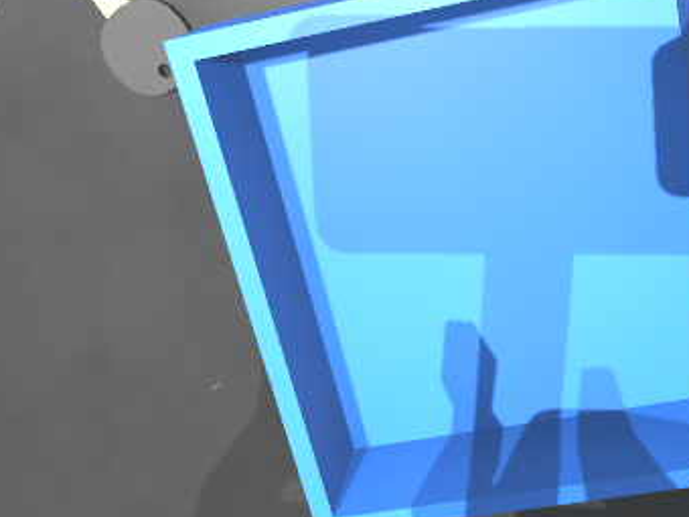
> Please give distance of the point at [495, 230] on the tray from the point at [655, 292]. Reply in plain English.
Taking depth into account, the point at [495, 230] on the tray and the point at [655, 292] are 2 inches apart.
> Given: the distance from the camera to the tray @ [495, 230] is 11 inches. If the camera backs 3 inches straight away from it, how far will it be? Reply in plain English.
It works out to 14 inches.
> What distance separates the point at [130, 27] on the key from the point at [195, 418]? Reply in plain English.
Between the point at [130, 27] on the key and the point at [195, 418], the distance is 5.2 inches.
